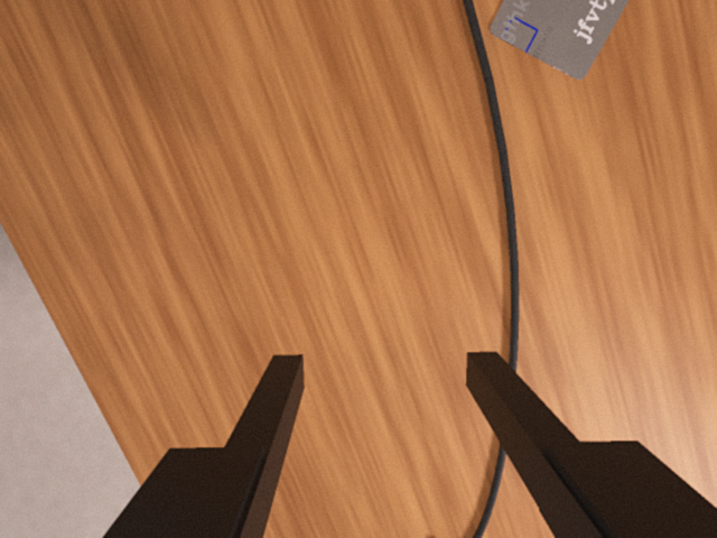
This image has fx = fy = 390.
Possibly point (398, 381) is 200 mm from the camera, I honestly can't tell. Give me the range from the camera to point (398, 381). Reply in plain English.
Point (398, 381) has a depth from the camera of 234 mm.

